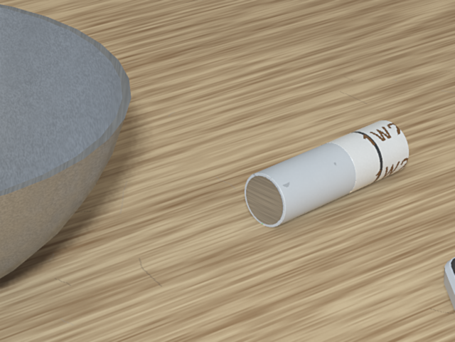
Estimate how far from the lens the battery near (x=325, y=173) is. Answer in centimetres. 68
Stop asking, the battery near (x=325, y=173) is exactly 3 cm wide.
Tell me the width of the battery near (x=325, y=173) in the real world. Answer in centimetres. 3
